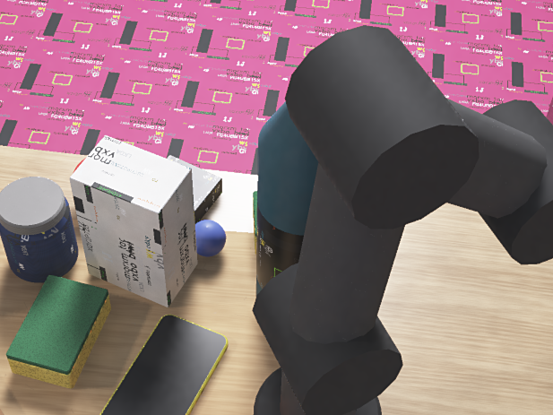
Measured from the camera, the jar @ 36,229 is 100 cm away.
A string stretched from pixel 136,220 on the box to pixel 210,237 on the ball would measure 13 cm.
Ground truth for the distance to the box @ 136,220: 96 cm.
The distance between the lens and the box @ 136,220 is 96 cm.
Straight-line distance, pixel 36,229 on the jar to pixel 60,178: 17 cm.
